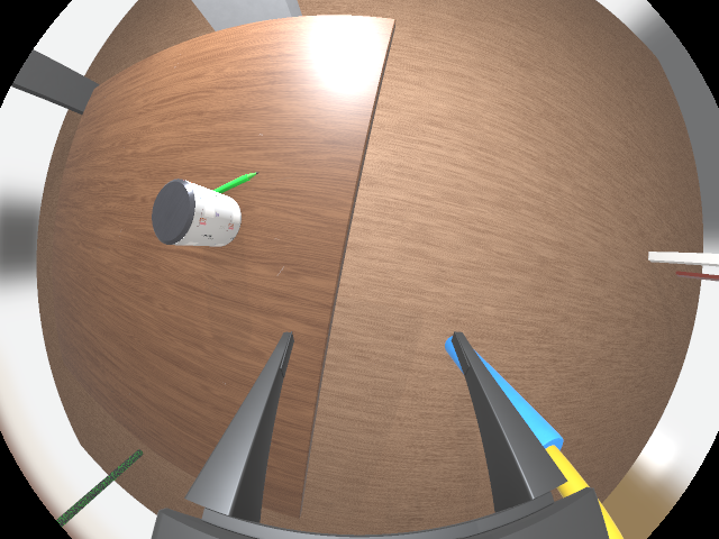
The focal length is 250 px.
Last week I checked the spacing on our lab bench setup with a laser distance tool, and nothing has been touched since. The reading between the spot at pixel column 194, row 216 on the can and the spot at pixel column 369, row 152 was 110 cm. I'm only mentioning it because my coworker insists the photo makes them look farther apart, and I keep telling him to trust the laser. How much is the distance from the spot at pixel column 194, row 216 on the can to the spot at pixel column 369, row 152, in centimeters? 110cm
